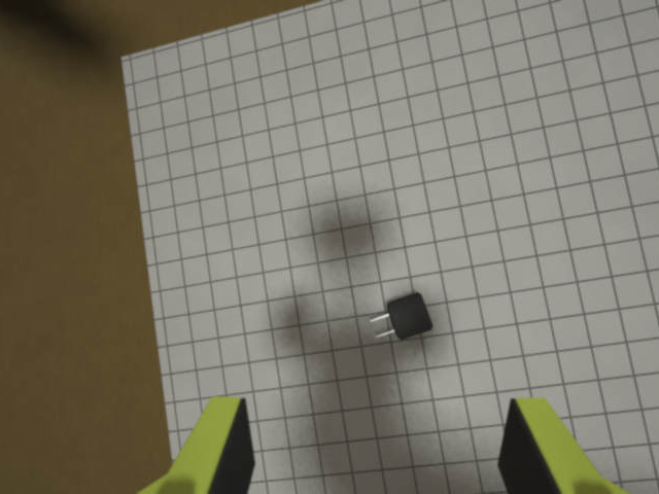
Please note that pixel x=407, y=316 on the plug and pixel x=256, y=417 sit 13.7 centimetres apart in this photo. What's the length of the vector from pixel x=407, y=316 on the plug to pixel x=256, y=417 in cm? 13.7 centimetres
